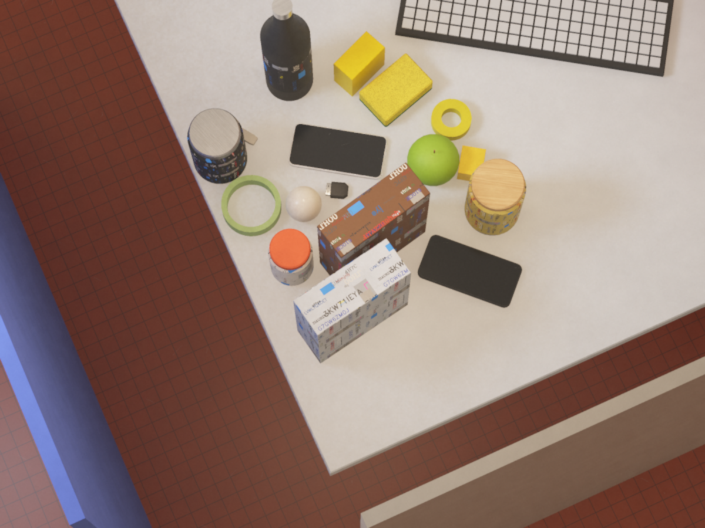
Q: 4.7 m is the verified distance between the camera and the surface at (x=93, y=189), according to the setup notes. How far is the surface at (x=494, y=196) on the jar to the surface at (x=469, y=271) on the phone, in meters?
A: 0.21
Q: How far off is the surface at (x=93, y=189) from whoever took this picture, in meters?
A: 4.7
